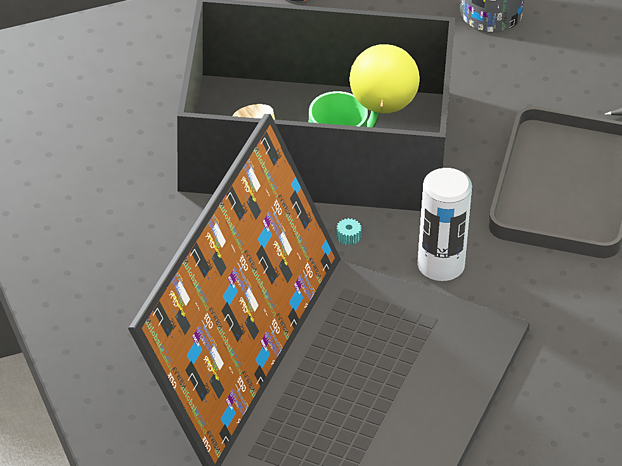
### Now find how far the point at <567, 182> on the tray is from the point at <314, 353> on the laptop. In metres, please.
approximately 0.4 m

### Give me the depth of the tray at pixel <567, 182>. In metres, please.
approximately 3.5 m

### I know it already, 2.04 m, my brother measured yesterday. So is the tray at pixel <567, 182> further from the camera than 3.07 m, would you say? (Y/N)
N

